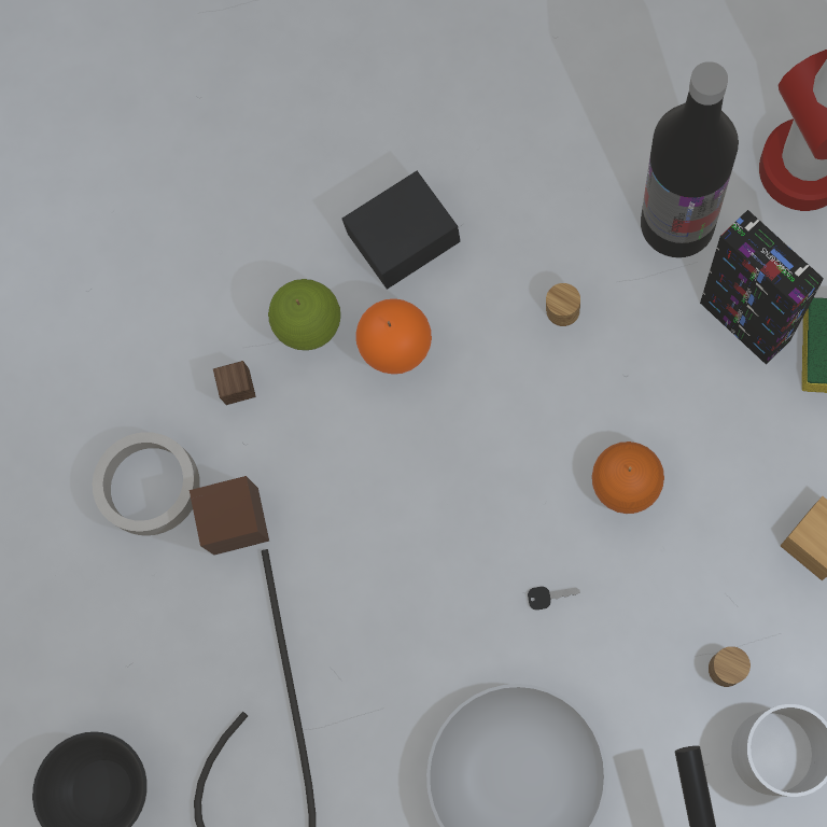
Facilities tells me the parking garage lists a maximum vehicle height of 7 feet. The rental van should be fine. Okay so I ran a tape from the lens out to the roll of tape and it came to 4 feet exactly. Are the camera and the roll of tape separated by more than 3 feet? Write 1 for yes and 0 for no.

1

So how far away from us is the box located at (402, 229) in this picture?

4 feet

